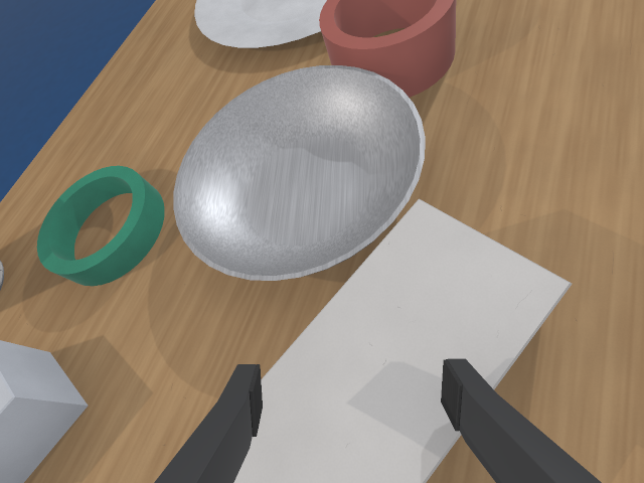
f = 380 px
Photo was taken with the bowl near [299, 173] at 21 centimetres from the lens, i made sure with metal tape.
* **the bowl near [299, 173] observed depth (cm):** 21
